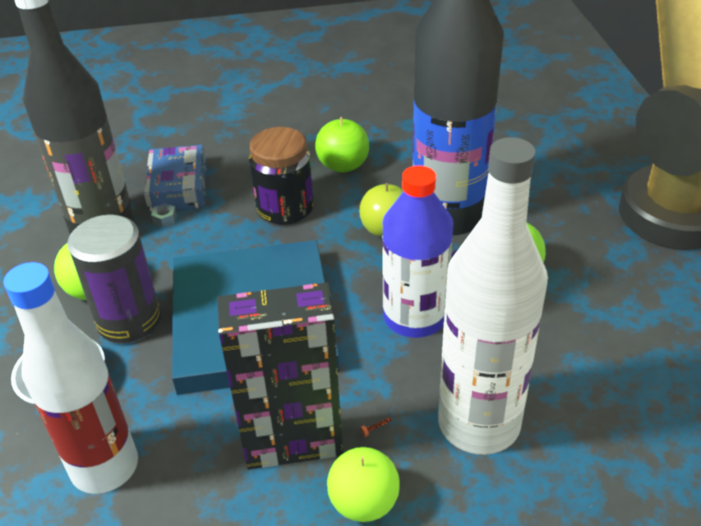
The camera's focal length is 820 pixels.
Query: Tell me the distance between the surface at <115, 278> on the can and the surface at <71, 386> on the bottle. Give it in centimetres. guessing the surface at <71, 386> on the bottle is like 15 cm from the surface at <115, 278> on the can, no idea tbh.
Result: 17.4 cm
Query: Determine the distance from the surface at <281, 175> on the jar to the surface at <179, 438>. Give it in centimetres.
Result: 31.5 cm
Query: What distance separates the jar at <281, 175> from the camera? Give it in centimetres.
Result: 91.5 cm
